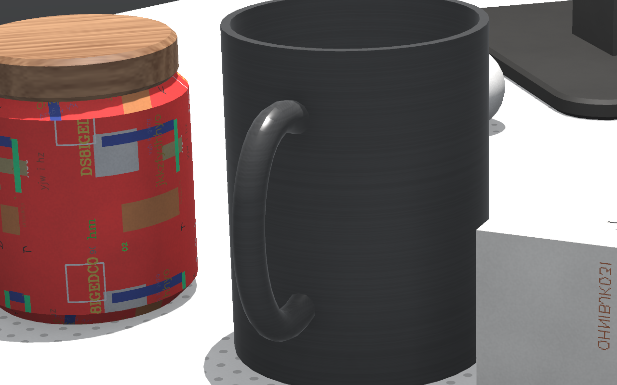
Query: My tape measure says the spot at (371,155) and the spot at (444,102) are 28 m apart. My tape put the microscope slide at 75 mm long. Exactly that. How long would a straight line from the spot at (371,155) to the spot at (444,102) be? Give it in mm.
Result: About 28 mm, going by the photo. Is 28 m a typo?
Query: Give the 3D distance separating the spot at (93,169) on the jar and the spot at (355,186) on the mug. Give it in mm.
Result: It's about 107 mm.
